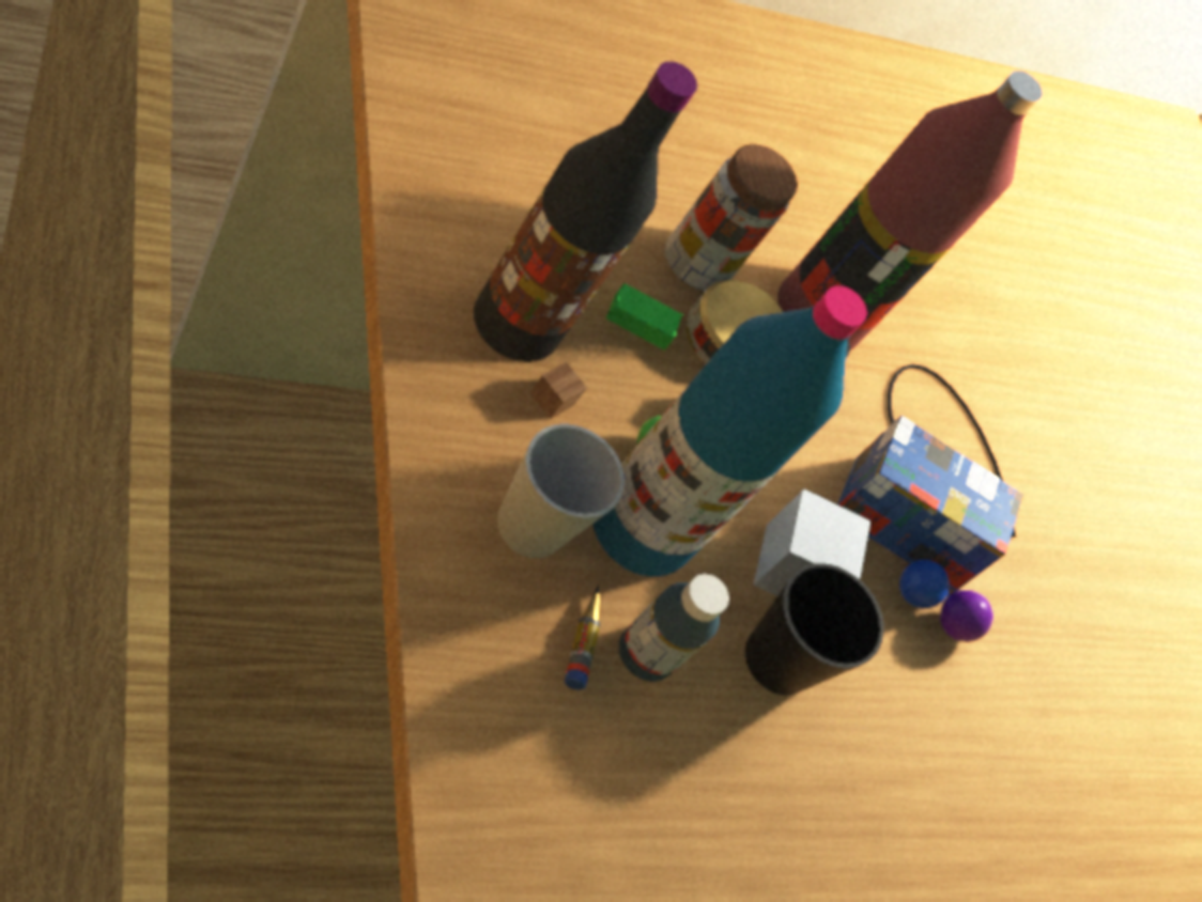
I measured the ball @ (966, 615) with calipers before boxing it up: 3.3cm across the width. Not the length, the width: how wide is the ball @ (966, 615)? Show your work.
Actual size = 3.3 cm (given)
No estimate is needed, so the answer is 3.3 cm.
